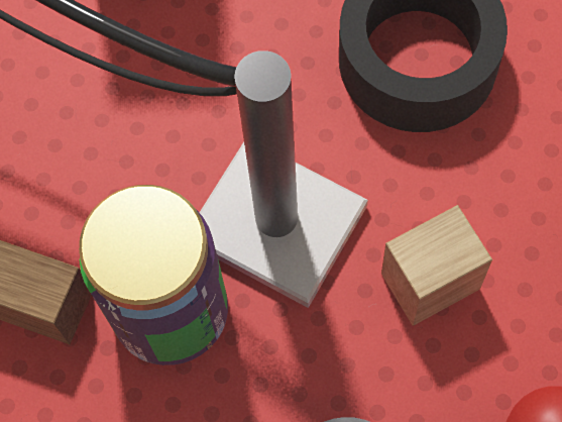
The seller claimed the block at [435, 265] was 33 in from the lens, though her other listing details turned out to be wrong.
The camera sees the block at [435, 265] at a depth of 29 in.
